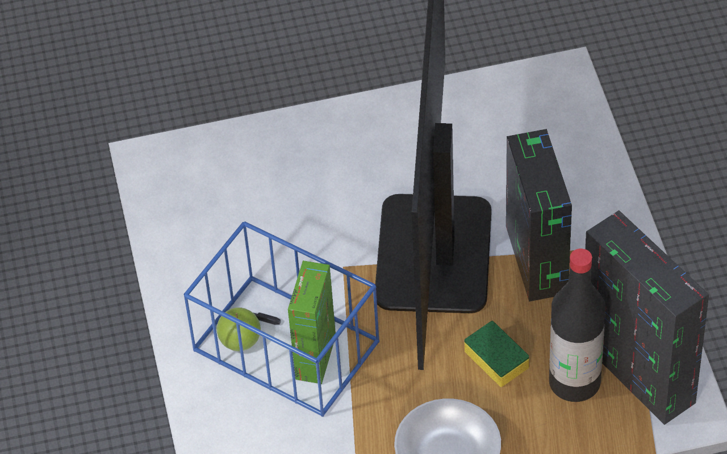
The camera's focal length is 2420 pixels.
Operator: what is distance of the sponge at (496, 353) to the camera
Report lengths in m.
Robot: 3.55
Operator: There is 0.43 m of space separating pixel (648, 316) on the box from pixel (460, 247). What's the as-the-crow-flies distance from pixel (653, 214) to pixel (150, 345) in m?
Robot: 0.98
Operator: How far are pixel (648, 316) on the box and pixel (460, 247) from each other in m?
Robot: 0.43
